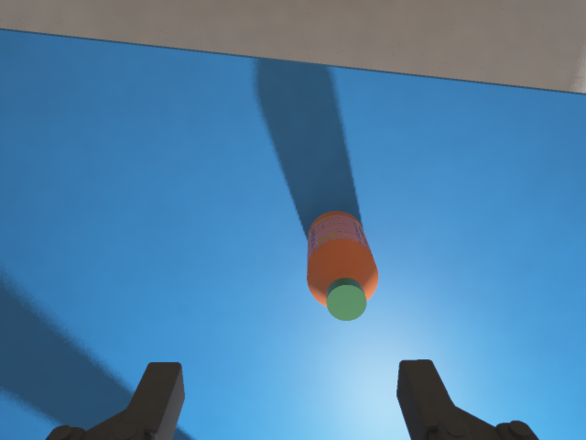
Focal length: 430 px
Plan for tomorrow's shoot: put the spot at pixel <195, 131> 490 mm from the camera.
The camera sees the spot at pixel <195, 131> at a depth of 438 mm.
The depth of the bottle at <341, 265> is 344 mm.
